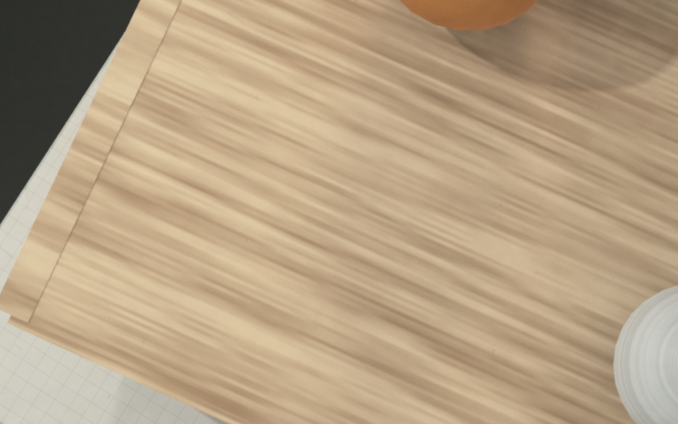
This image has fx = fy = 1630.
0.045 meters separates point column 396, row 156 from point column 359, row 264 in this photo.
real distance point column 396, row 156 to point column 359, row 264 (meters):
0.045
